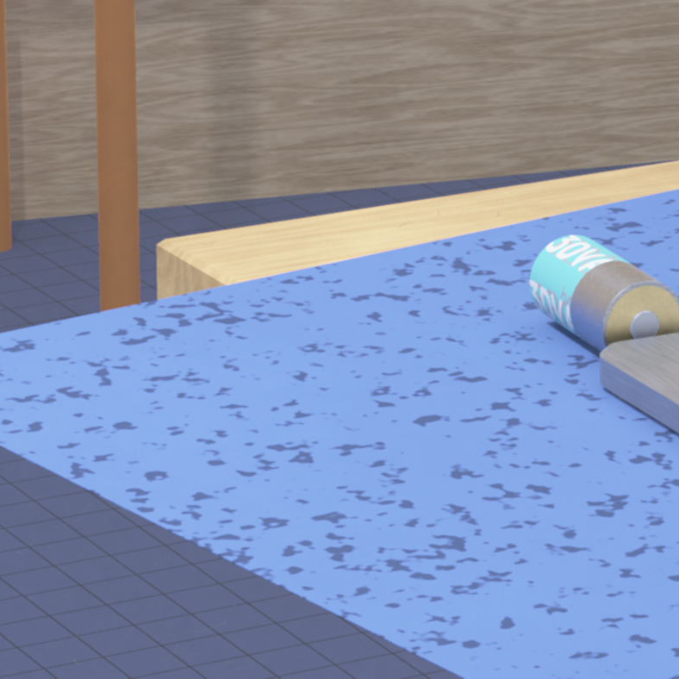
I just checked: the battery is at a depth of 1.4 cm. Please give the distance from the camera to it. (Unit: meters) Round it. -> I think there's been a mix-up: it looks like 1.4 m, not 1.4 cm.
